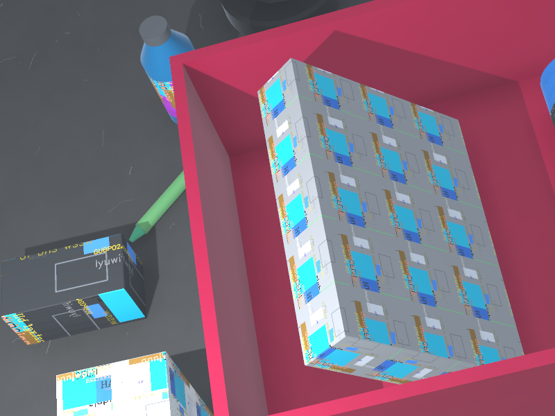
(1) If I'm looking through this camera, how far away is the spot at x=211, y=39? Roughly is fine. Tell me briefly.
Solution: 143 cm or so.
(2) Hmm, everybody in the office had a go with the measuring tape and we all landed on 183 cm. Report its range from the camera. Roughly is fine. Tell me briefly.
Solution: According to the information above, 183 cm.
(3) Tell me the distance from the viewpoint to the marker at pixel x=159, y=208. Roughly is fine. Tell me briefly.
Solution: That's 168 cm.
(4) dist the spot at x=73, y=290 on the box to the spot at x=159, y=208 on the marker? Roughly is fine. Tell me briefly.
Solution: It comes to 18 cm.
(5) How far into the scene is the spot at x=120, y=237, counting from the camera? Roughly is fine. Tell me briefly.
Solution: It's 158 cm away.
